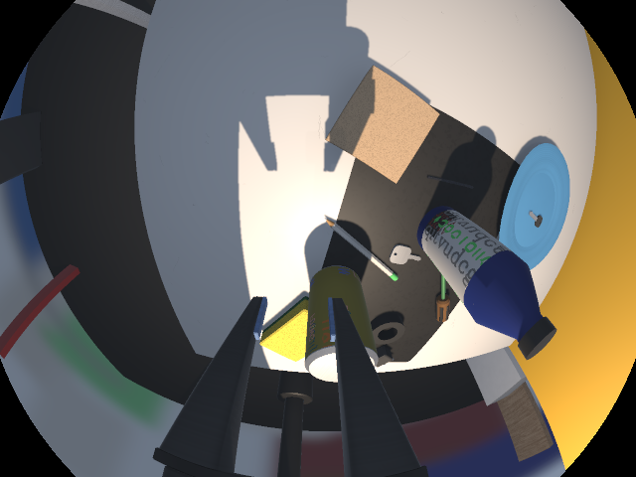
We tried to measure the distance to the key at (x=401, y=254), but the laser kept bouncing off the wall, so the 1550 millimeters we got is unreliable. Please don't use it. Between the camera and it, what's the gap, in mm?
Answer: 245
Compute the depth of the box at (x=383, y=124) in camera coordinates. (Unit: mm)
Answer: 160
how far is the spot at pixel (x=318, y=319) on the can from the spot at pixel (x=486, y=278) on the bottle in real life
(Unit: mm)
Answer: 146
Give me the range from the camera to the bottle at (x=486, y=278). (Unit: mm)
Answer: 118
